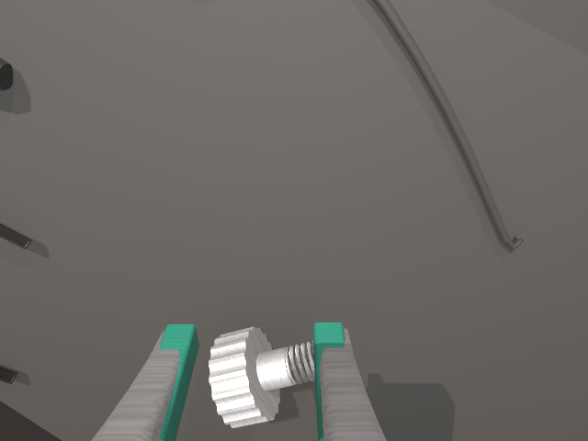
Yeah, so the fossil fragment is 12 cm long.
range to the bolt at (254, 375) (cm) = 21
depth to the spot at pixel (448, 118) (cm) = 17
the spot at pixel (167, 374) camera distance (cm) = 8
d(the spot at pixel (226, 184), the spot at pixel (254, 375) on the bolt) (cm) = 10
